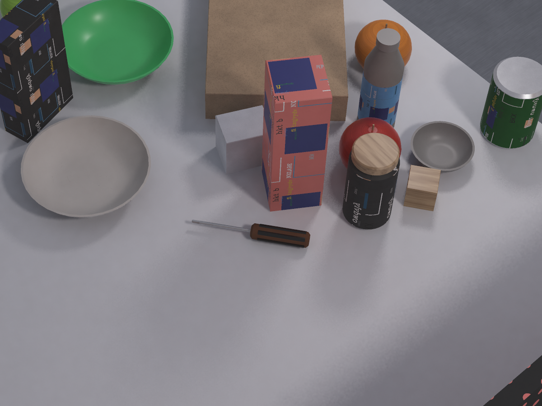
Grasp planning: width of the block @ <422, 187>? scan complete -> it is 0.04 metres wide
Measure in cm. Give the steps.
True span = 4.0 cm (from the question)
So the width is 4.0 cm.
